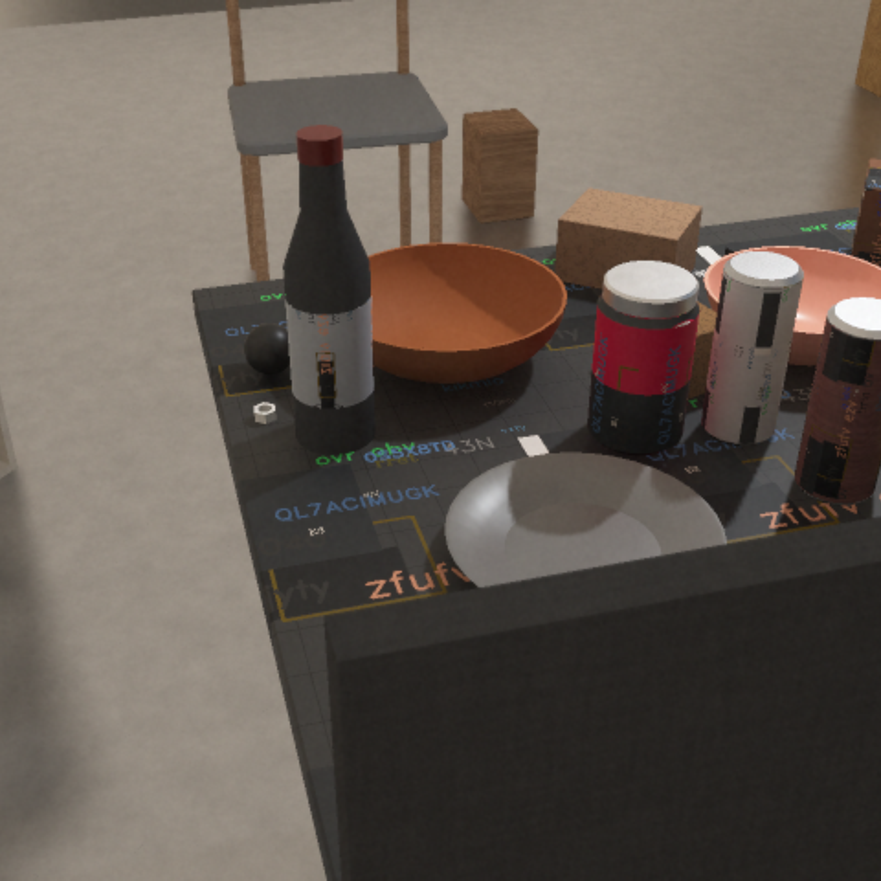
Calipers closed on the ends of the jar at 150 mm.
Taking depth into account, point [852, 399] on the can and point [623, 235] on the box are 372 mm apart.
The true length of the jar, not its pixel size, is 150 mm.
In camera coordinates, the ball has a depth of 1033 mm.
